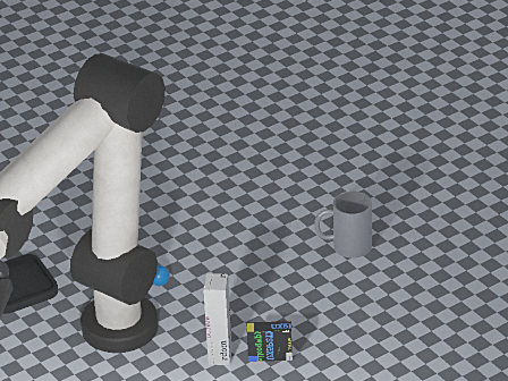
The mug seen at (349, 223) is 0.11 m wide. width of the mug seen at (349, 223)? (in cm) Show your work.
Physical size ~ 11.0 cm (as stated)
There's nothing to calculate: the width is 11.0 cm.
